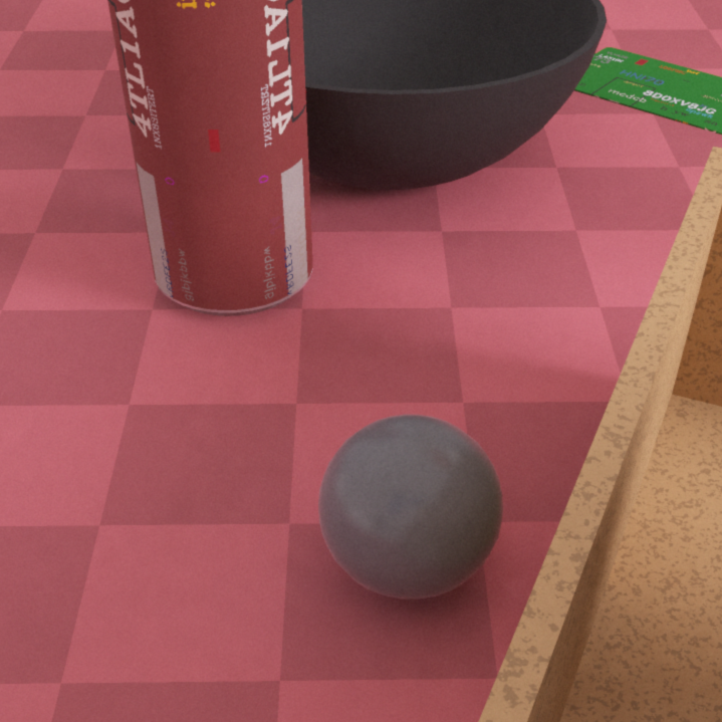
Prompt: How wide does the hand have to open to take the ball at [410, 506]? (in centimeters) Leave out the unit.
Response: 4.1

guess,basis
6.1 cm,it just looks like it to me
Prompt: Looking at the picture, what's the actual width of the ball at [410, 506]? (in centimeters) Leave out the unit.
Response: 4.1

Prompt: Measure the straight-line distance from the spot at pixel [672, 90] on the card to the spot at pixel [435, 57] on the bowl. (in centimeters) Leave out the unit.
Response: 10.8

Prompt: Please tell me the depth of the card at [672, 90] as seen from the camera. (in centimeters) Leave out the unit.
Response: 45.5

